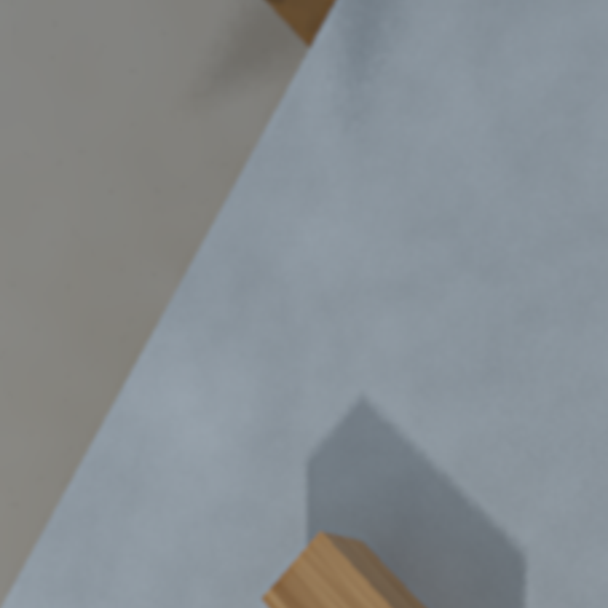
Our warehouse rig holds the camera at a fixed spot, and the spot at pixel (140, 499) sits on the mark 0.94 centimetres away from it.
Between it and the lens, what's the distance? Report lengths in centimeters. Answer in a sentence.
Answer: I think there's been a mix-up: it looks like 31.6 centimetres, not 0.94 centimetres.
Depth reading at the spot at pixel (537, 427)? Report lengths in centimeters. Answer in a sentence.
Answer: I'd estimate 27.1 centimetres.
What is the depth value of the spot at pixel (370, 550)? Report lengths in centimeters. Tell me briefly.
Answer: About 28 centimetres.
